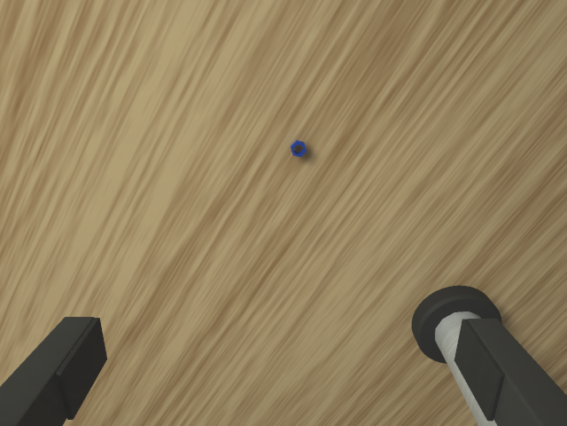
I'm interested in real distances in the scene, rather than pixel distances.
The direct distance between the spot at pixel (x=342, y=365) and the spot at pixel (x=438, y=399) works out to 13 cm.
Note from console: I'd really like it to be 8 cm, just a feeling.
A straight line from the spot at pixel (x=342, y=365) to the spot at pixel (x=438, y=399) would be 13 cm long.
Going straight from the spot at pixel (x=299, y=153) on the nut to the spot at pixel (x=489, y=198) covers 19 cm.
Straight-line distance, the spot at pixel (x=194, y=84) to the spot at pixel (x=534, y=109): 30 cm.
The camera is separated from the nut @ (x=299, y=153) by 38 cm.
